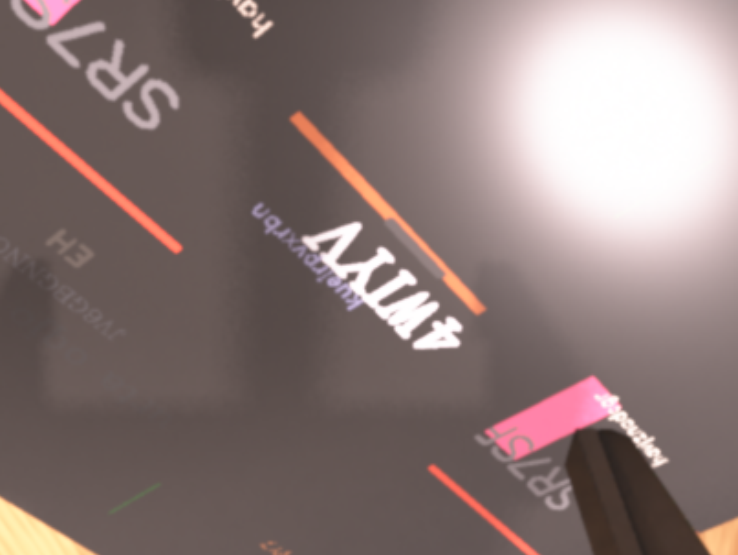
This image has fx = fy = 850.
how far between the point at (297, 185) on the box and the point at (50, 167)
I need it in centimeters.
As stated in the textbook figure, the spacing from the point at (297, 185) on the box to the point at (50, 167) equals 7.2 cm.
7.2
